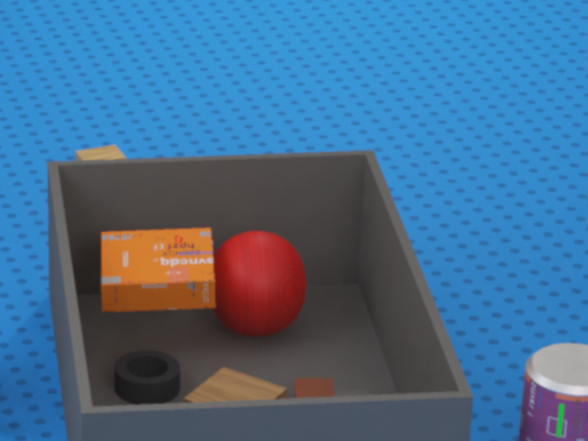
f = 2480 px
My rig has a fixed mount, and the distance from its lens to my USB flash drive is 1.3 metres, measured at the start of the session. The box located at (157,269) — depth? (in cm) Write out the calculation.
Actual size: about 8.5 cm
Opposite edges: (101, 272), (213, 267)
Size in the image = sqrt((213 - 101)^2 + (272 - 267)^2) = 112 px
Depth = focal length * actual size / size in the image = 2480 * 8.5 / 112 = 188.2 cm
